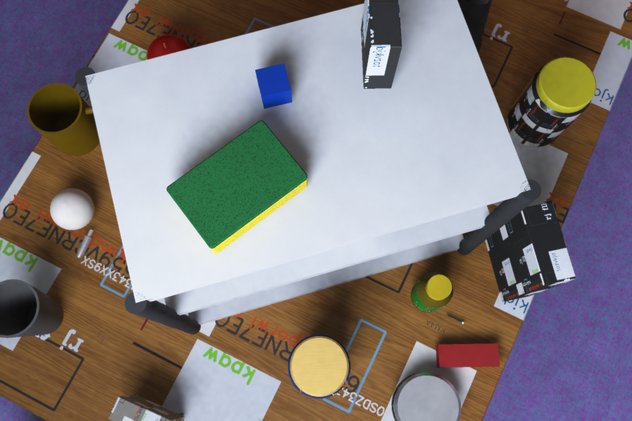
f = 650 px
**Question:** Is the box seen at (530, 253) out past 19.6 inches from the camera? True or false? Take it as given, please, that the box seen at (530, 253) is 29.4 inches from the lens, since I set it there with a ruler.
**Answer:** True.

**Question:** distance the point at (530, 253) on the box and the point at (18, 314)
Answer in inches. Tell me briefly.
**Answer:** 25.5 inches

